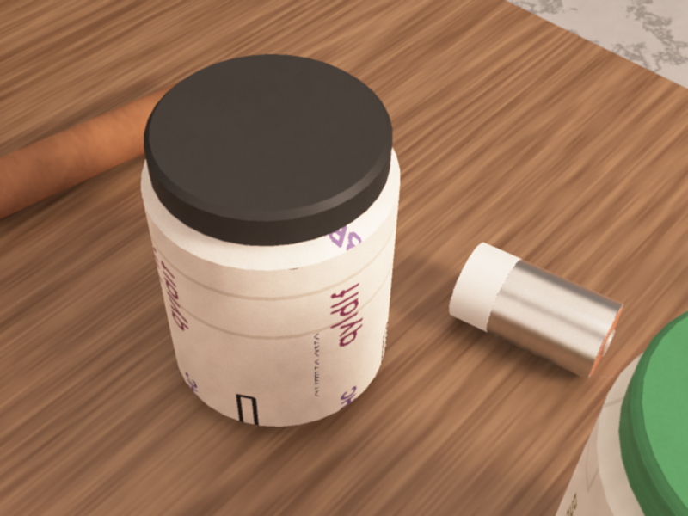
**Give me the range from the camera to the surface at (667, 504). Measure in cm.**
18.9 cm

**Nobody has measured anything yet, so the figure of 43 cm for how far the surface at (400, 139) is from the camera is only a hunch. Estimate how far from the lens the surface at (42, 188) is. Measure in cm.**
41.4 cm

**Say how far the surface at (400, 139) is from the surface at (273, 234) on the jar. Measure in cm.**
20.5 cm

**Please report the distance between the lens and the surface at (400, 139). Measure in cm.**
46.1 cm

